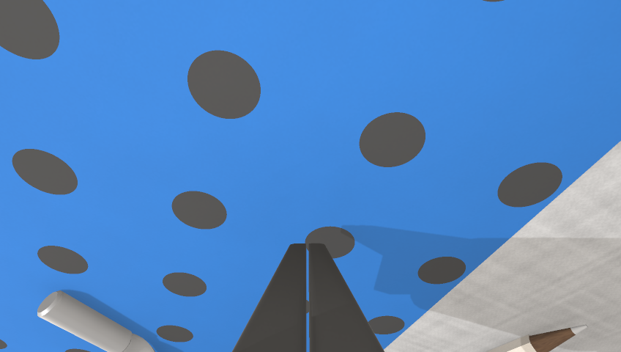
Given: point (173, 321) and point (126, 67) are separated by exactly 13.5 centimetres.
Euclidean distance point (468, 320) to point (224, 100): 15.7 centimetres
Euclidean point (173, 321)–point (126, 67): 13.5 centimetres
